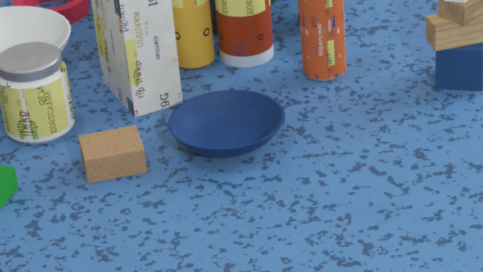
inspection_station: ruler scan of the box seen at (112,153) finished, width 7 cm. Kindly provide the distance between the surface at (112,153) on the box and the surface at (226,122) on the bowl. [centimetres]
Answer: 16
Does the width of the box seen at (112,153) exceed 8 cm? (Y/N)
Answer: N
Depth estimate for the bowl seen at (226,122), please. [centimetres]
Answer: 164
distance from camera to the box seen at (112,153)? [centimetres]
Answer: 155
